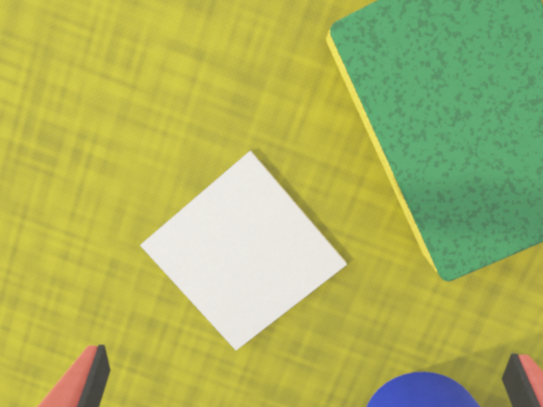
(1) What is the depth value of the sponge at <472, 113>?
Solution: about 195mm
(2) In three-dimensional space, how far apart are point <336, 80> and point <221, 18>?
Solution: about 53mm
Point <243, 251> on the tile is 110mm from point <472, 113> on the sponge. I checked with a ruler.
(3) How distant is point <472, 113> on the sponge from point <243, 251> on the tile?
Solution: 110mm
